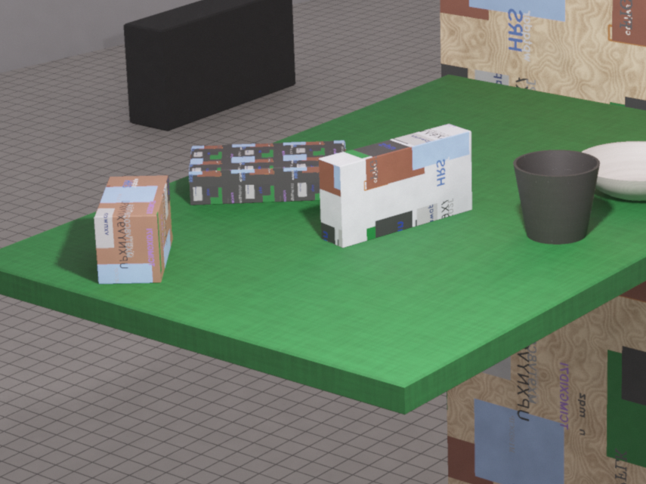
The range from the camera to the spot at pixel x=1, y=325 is 4.3 metres.
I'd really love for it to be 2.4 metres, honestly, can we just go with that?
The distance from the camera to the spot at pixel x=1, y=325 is 4.3 metres.
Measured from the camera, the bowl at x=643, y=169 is 2.6 metres away.
